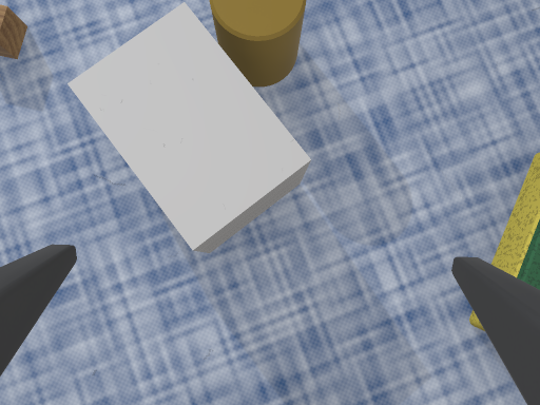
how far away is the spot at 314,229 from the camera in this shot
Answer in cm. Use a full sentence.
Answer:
Seen from the camera, the spot at 314,229 lies at a depth of 22.8 centimeters.
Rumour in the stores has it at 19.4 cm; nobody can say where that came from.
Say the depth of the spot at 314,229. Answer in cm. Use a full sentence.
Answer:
The spot at 314,229 is at a depth of 22.8 centimeters.
